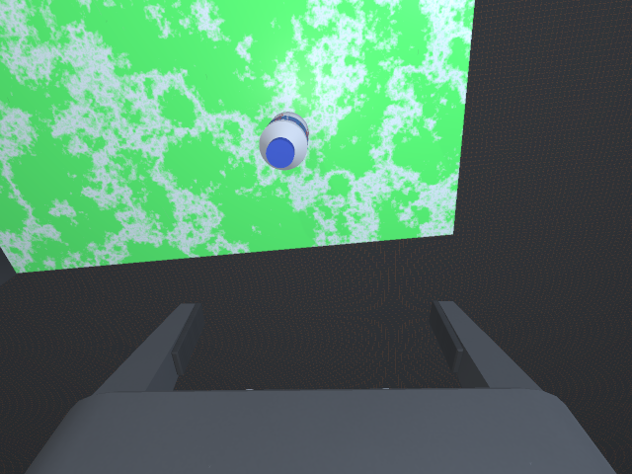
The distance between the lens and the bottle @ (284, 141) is 35 centimeters.
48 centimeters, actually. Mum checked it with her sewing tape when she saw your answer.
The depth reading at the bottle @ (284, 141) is 48 centimeters.
